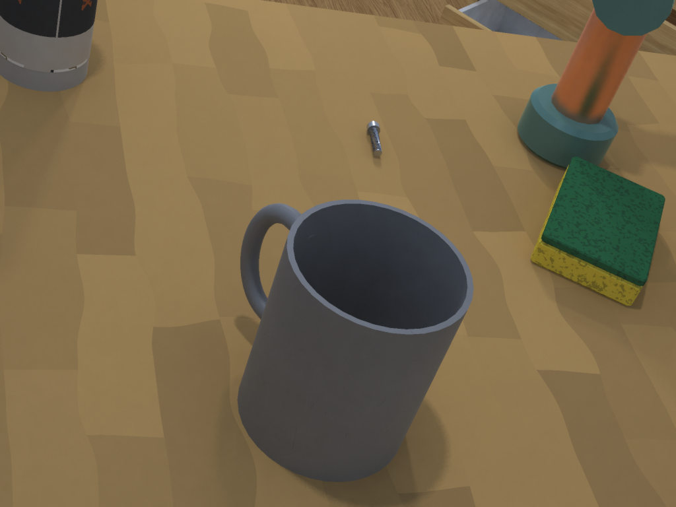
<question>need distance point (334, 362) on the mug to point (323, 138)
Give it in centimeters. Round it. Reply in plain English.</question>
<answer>The 3D distance between point (334, 362) on the mug and point (323, 138) comes to 30 centimetres.</answer>
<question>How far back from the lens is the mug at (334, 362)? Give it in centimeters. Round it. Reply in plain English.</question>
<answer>Along the camera's viewing axis, the mug at (334, 362) is 47 centimetres out.</answer>
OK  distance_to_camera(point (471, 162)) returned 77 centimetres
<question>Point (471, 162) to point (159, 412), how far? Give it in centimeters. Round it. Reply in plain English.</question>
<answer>Going straight from point (471, 162) to point (159, 412) covers 34 centimetres.</answer>
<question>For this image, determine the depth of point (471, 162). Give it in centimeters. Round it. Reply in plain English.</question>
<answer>Seen from the camera, point (471, 162) lies at a depth of 77 centimetres.</answer>
